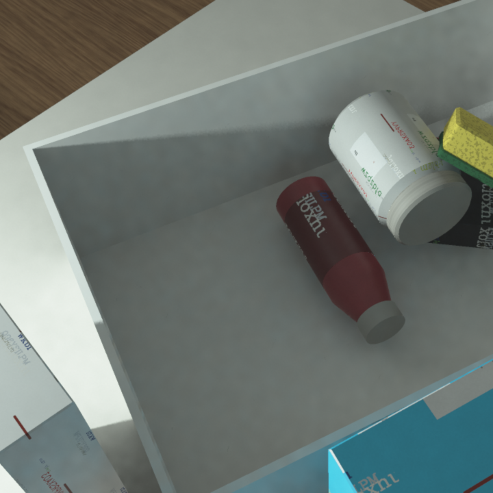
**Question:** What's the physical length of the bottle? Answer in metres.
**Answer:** 0.134 meters

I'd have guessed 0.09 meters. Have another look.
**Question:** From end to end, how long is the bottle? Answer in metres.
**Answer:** 0.134 meters

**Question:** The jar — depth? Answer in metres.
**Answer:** 0.543 meters

